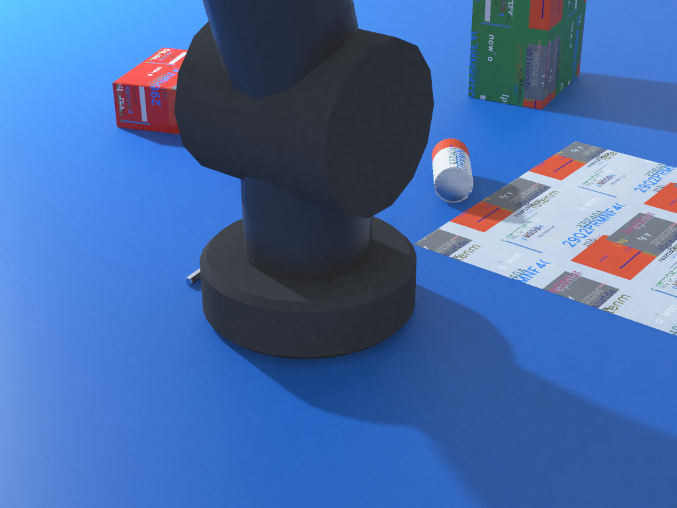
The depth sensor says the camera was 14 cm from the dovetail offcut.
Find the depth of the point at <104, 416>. The camera is 55.5 cm from the point at <104, 416>.
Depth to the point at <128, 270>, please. Roughly 68.4 cm.
